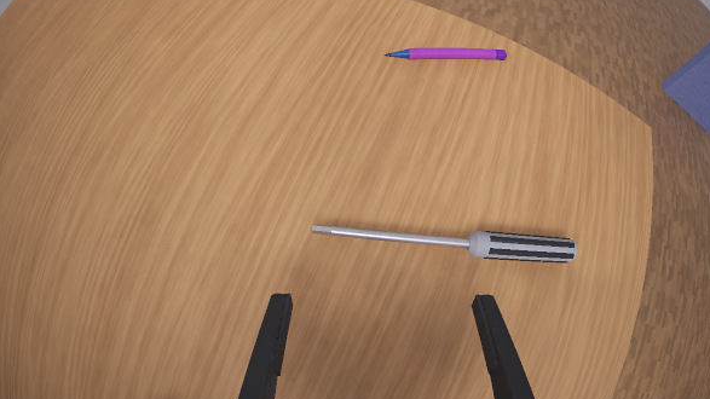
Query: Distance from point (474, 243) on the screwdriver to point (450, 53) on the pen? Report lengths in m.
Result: 0.127 m
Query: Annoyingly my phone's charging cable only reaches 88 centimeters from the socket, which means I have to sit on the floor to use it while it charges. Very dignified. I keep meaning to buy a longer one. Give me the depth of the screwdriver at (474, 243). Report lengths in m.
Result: 0.151 m
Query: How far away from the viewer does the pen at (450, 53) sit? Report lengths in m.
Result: 0.19 m
